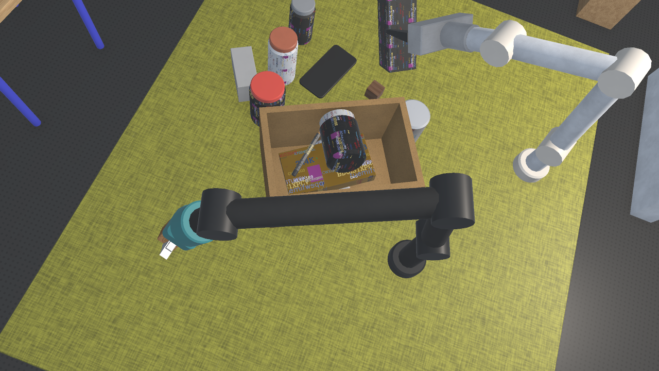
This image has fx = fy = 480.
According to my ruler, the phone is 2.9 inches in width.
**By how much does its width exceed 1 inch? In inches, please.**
1.9 inches

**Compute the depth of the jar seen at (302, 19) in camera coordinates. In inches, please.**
approx. 44.5 inches

